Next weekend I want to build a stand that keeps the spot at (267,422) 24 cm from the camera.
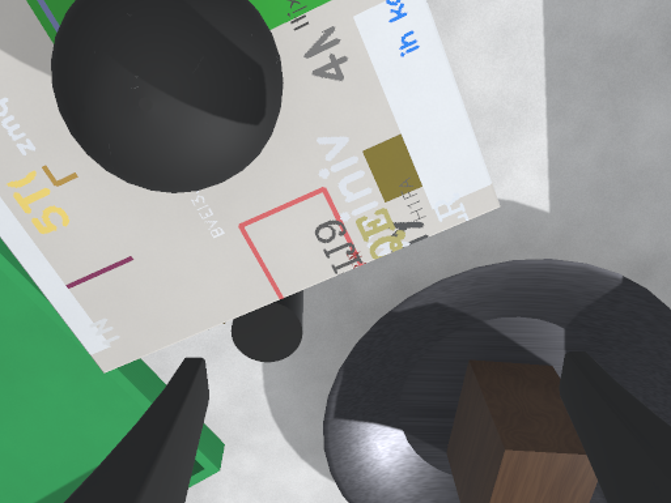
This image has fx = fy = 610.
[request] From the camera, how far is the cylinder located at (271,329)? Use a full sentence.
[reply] The distance between the lens and the cylinder located at (271,329) is 26 cm.
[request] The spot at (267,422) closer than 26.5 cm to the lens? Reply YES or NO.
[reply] NO
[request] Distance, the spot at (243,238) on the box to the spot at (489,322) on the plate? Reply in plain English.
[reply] Straight-line distance, the spot at (243,238) on the box to the spot at (489,322) on the plate: 15 cm.
